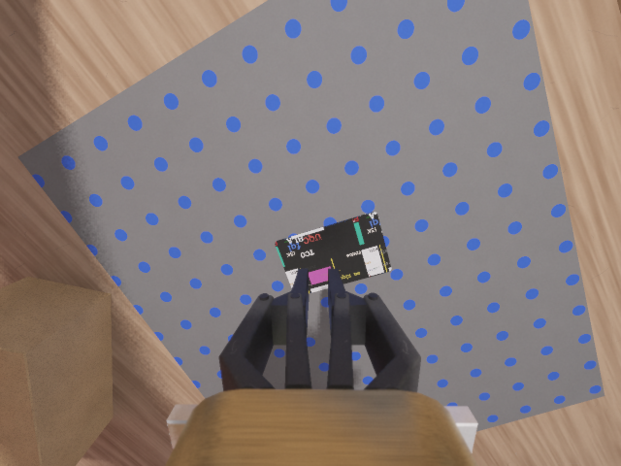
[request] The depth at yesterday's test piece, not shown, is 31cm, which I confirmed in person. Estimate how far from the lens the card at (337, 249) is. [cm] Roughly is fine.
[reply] 21
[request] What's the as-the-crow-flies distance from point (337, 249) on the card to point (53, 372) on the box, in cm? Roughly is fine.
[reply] 23
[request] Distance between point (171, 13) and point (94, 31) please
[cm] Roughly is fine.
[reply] 5
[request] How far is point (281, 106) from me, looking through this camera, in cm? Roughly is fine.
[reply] 18
